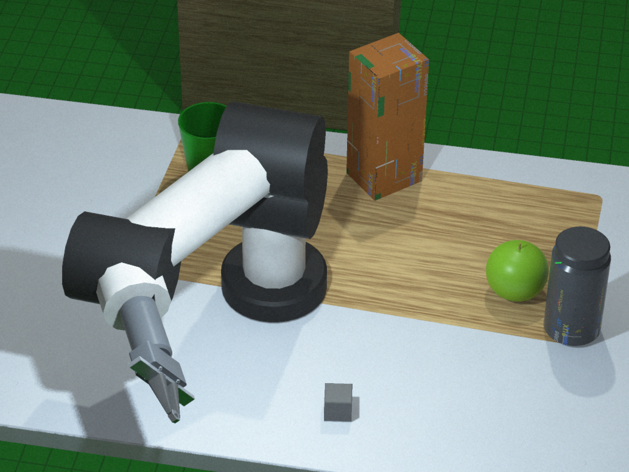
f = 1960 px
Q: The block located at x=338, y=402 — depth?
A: 7.6 ft, roughly.
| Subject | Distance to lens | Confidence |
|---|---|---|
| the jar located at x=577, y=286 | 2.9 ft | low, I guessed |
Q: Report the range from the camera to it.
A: It's about 7.7 ft away.
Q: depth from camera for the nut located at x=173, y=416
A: Roughly 6.9 ft from the viewpoint.
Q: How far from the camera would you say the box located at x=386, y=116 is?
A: Close to 8.3 ft.
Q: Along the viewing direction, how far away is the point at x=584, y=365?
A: Roughly 7.9 ft.
